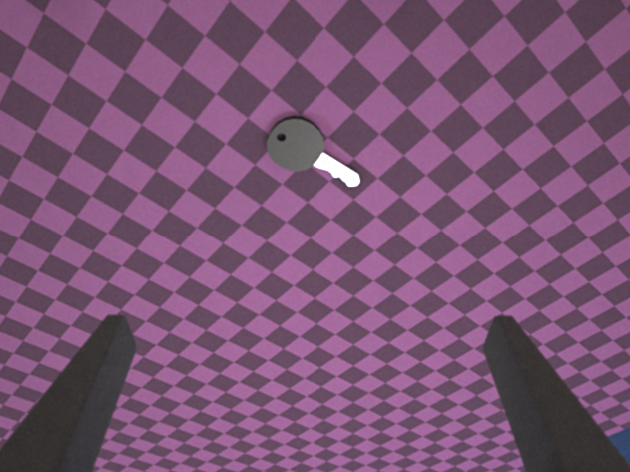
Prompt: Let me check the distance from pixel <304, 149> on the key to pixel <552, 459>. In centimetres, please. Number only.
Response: 14.7

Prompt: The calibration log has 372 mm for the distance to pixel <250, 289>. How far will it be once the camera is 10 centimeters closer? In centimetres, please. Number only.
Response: 27.2

